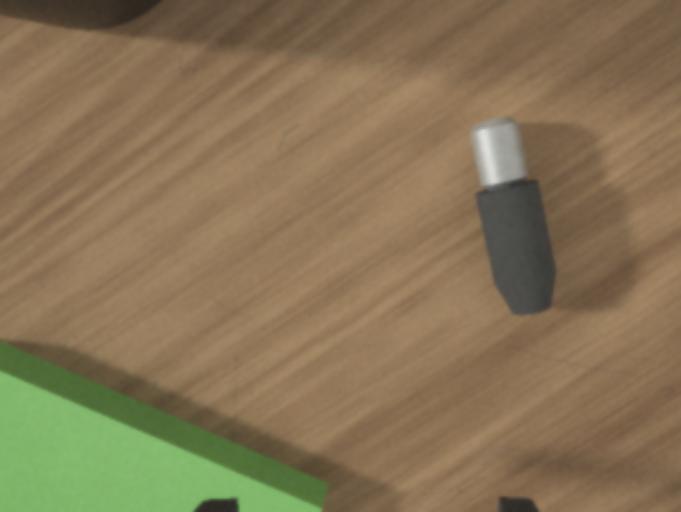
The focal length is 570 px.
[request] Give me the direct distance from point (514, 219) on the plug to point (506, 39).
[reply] about 3.9 cm
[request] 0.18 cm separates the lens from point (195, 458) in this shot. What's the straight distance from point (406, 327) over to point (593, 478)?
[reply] about 5.7 cm
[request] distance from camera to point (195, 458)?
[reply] That 0.18 cm doesn't fit this picture. I'd estimate 12.9 cm.
